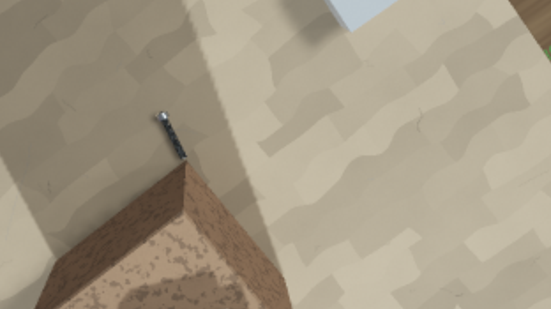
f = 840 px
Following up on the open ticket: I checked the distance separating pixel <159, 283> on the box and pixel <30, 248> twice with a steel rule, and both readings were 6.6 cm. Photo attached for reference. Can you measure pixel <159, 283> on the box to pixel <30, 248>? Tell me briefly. The vector from pixel <159, 283> on the box to pixel <30, 248> has a length of 6.6 cm.
